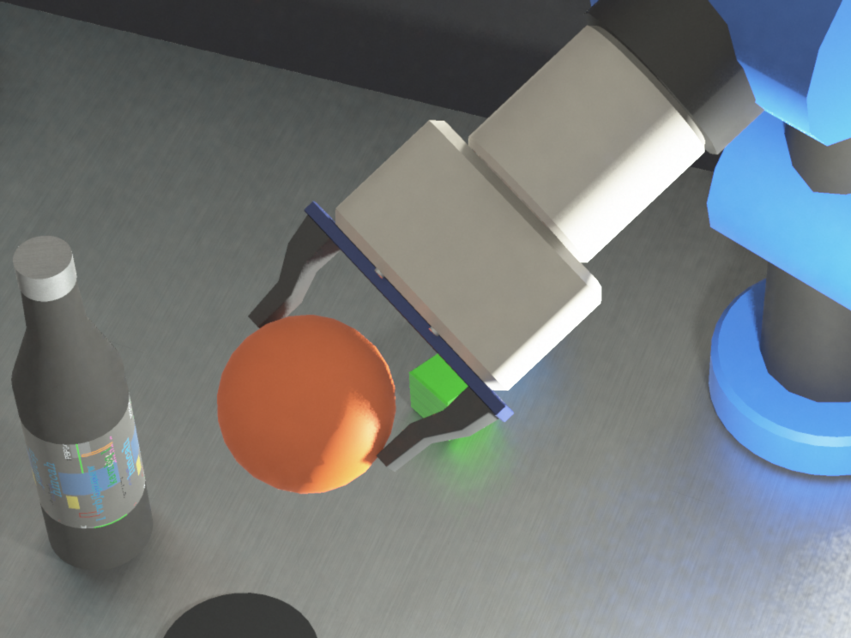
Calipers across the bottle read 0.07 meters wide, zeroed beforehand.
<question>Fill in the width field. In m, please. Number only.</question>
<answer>0.07</answer>
